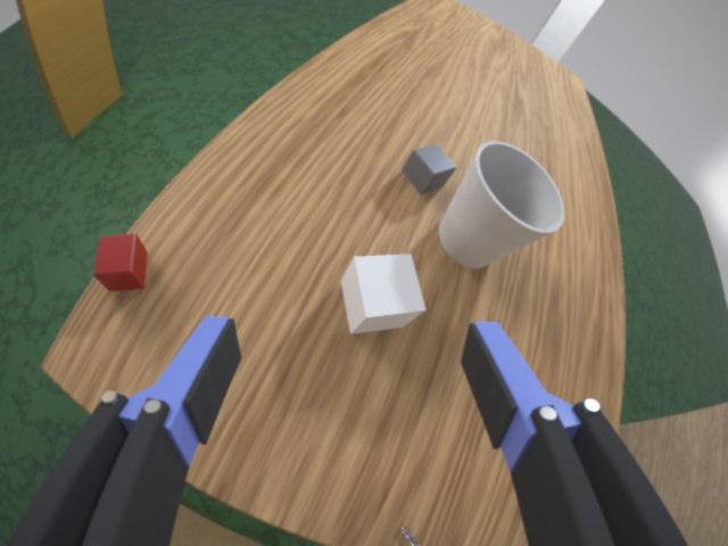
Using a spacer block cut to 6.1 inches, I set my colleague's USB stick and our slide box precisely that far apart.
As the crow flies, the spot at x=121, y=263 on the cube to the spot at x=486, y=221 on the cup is 9.7 inches.
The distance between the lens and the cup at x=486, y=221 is 8.7 inches.
